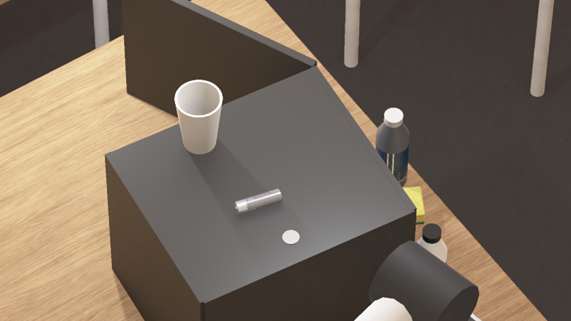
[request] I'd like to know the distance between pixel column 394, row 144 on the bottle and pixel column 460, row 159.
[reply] Roughly 1.26 meters
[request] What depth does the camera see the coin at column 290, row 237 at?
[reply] Roughly 4.92 meters
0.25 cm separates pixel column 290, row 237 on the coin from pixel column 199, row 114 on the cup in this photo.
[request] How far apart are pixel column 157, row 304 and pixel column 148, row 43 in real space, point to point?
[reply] Roughly 0.48 meters
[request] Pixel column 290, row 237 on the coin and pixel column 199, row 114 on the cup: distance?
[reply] That 0.25 cm doesn't fit this picture. I'd estimate 0.25 meters.
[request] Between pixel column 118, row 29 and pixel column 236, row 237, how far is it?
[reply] Roughly 1.84 meters
